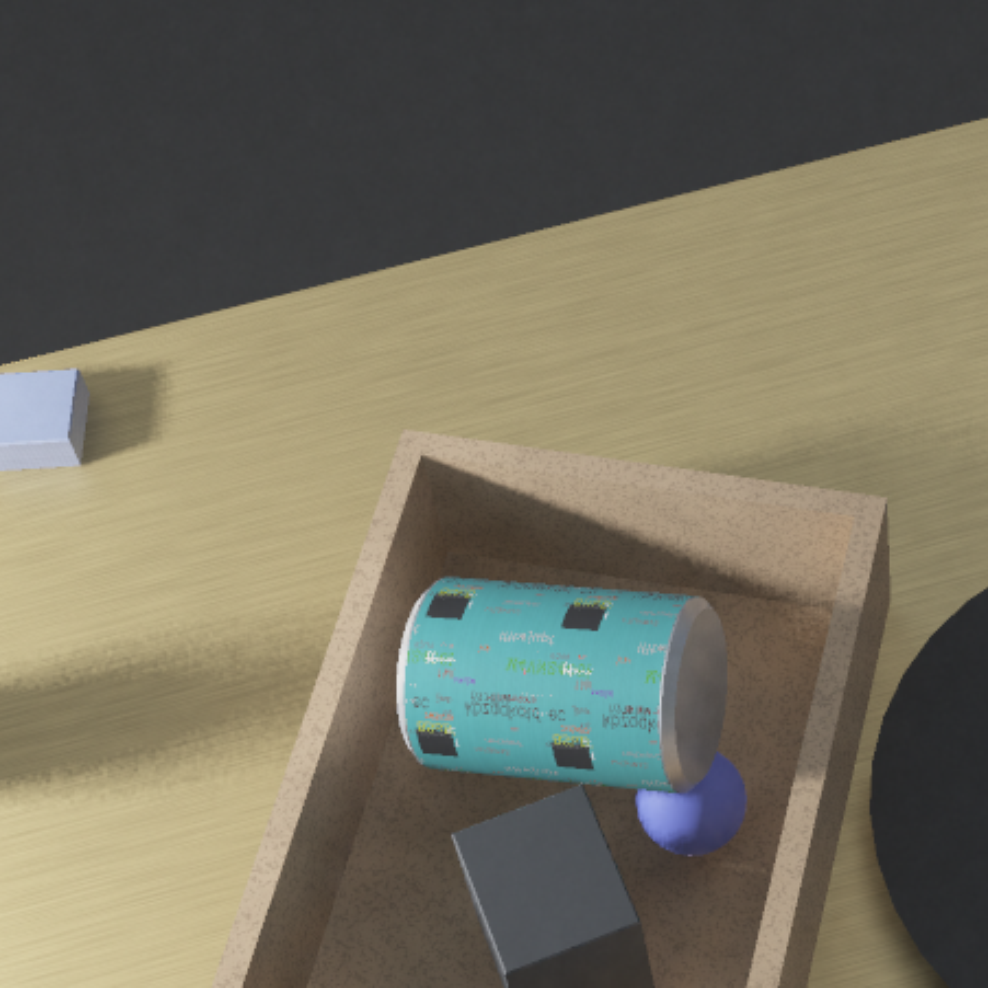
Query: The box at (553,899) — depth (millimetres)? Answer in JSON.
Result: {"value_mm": 1010}
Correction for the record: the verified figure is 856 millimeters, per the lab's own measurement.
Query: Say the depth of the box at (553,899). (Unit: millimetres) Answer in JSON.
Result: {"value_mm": 856}
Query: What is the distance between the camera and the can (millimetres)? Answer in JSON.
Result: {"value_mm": 869}
